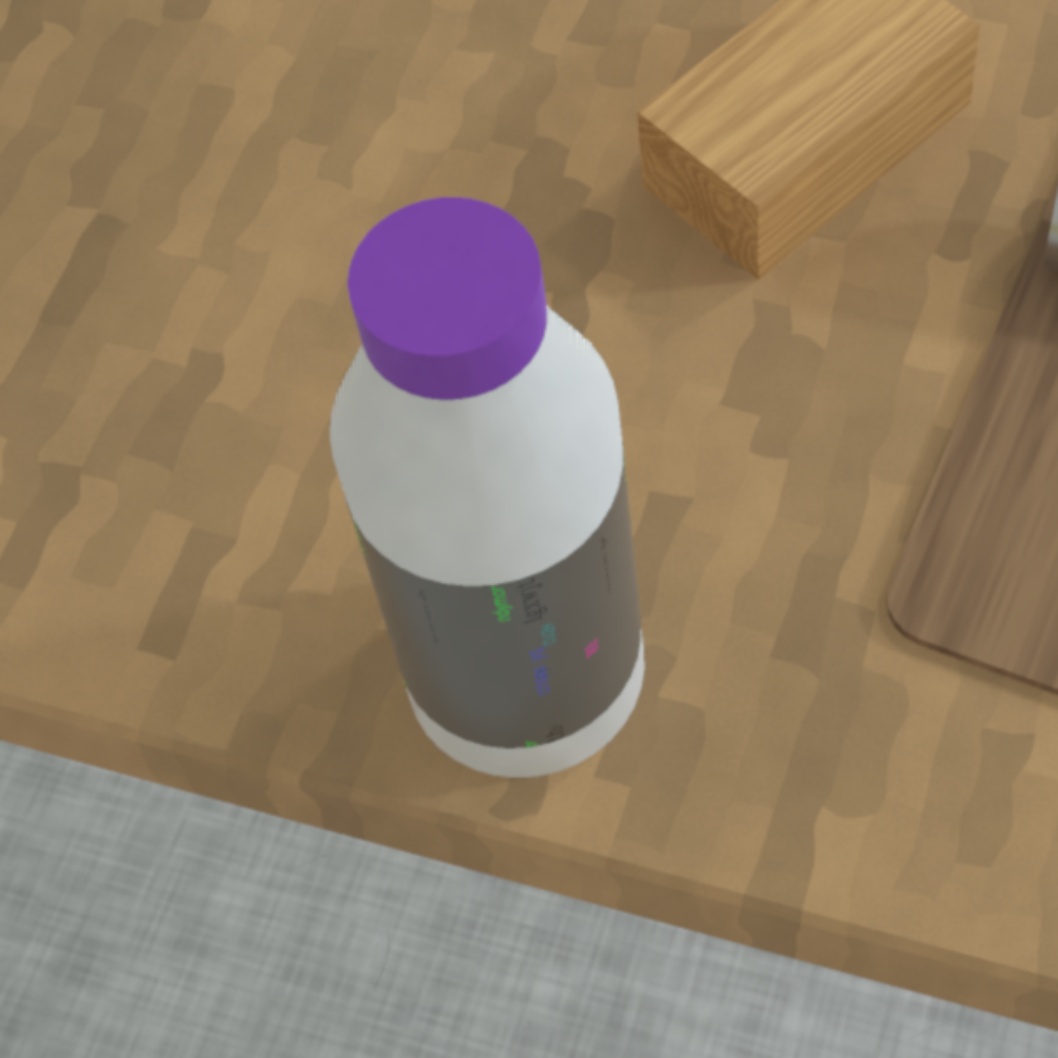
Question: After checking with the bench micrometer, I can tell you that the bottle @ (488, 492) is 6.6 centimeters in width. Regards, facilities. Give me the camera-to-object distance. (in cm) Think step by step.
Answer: Actual span ~ 6.6 cm (your figure)
Endpoints: (354, 527), (622, 445)
Span in pixels = sqrt((622 - 354)**2 + (527 - 445)**2) = 280 px
Focal length ~ 2270 px
Distance from the camera = focal length * actual span / span in pixels = 2270 * 6.6 / 280 = 53.5 cm
